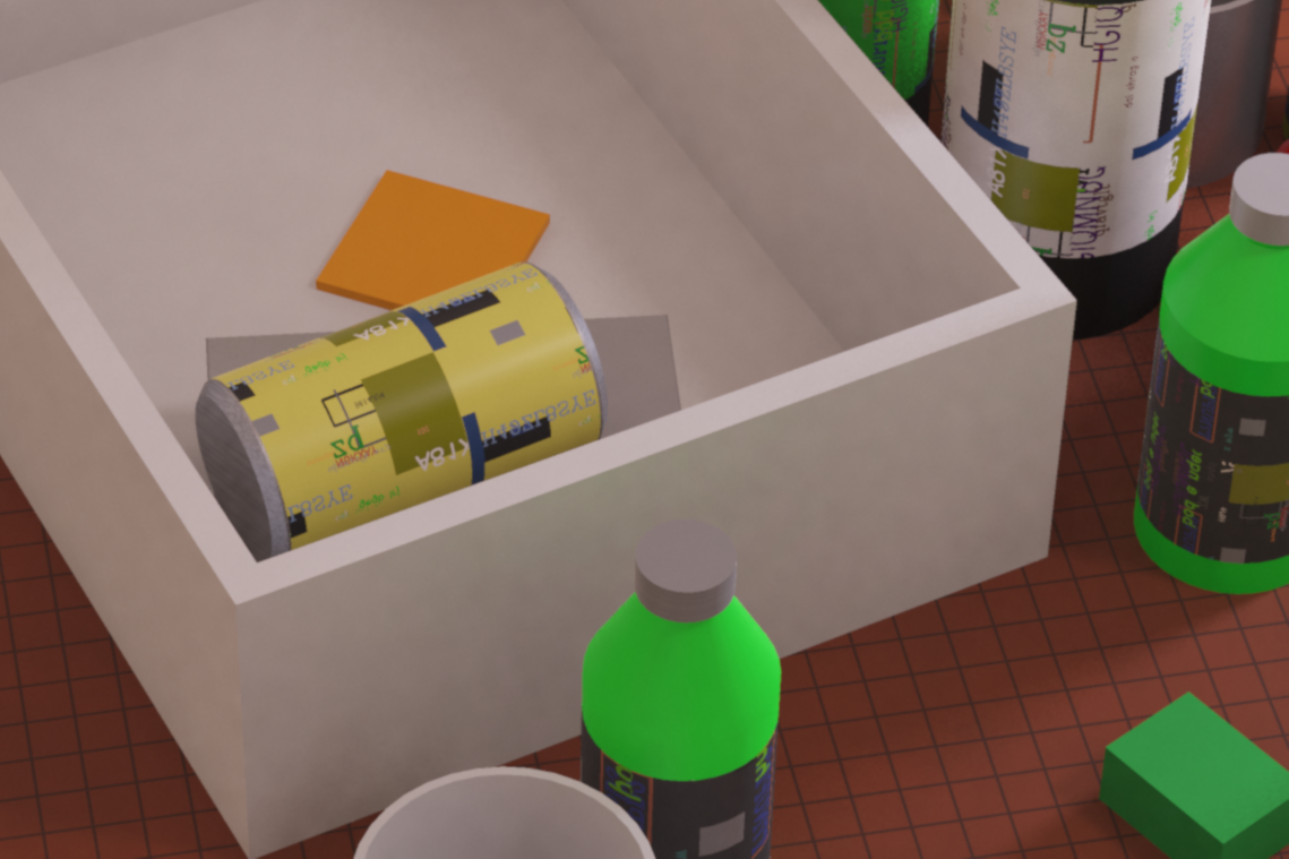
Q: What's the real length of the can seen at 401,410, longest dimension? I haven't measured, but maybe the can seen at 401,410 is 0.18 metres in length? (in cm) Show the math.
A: Depth ≈ 159.8 cm
Endpoints: (208, 477), (591, 339)
Apparent span = √((591 - 208)² + (477 - 339)²) = 407 px
Focal length ≈ 4920 px
Actual span = depth × apparent span / focal length = 159.8 × 407 / 4920 = 13.2 cm
